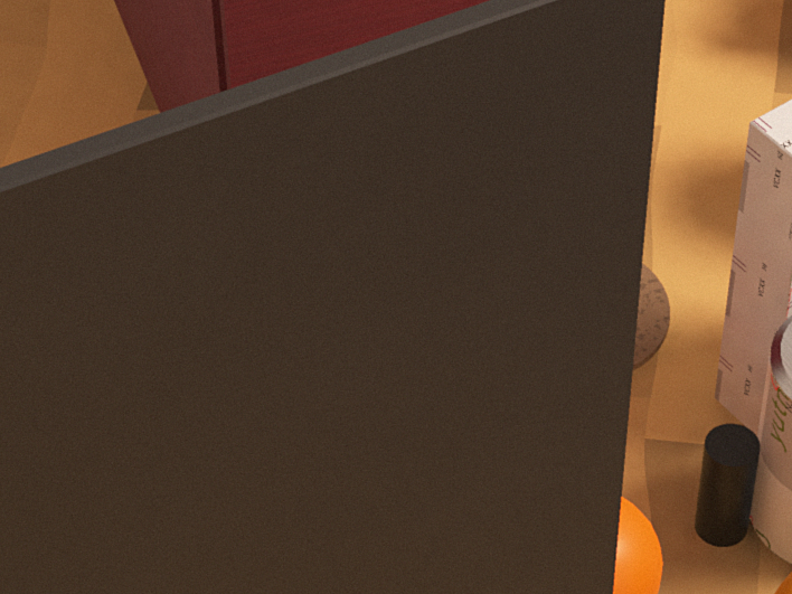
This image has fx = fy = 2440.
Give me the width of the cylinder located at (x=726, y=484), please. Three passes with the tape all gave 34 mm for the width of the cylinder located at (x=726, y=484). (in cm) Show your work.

Real span ~ 3.4 cm (from the question)
No estimate is needed, so the answer is 3.4 cm.
